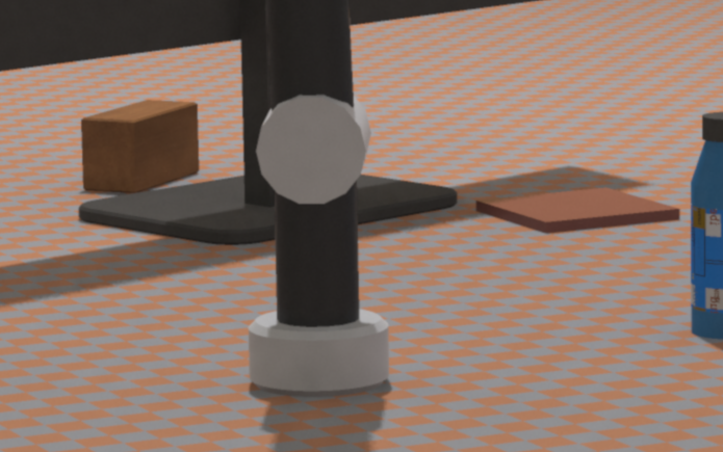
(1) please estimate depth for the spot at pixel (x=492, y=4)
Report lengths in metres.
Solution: 2.68 m
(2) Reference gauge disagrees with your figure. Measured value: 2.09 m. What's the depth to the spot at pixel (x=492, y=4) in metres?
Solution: 2.09 m
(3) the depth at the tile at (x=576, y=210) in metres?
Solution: 1.95 m
